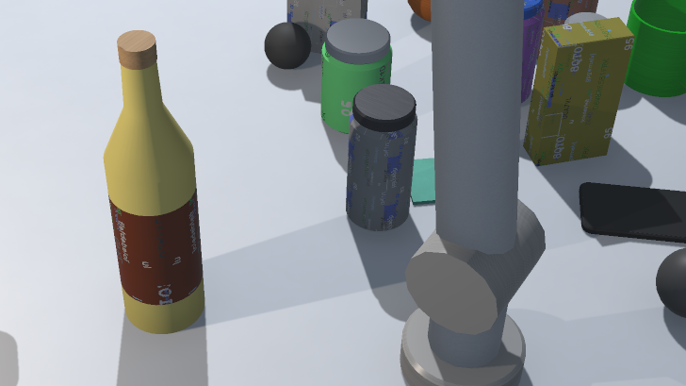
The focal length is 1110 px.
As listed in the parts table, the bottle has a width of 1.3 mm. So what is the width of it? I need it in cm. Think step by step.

1.3 mm can't be right, so I'll go by the picture.
Distance from the camera ≈ 93.4 cm
Endpoints: (107, 185), (195, 178)
Size in pixels = √((195 - 107)² + (185 - 178)²) = 88 px
Physical size = distance from the camera · size in pixels / focal length = 93.4 · 88 / 1110 = 7.4 cm
